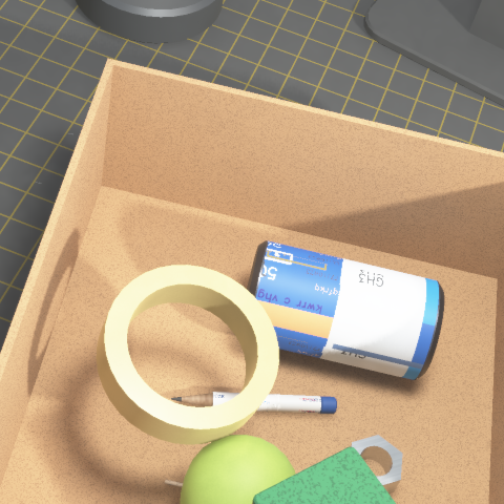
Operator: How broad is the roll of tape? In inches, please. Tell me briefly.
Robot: The roll of tape measures 3.9 in across.
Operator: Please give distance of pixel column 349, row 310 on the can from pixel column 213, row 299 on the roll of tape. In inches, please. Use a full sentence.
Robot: Pixel column 349, row 310 on the can and pixel column 213, row 299 on the roll of tape are 3.6 in apart.
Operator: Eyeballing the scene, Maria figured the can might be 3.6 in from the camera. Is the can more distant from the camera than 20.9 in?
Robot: Yes
